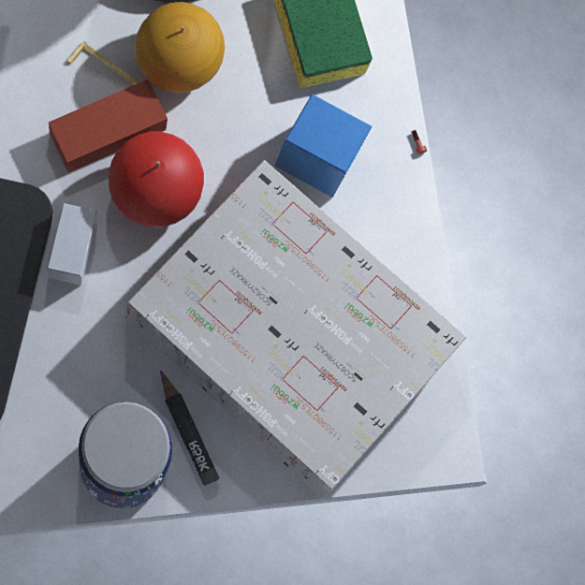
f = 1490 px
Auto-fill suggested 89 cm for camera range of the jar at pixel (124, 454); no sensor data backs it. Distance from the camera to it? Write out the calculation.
Real size: about 6.8 cm
Endpoints: (79, 455), (171, 455)
Size in pixels = 171 - 79 = 92 px
Distance from the camera = focal length * real size / size in pixels = 1490 * 6.8 / 92 = 110.1 cm
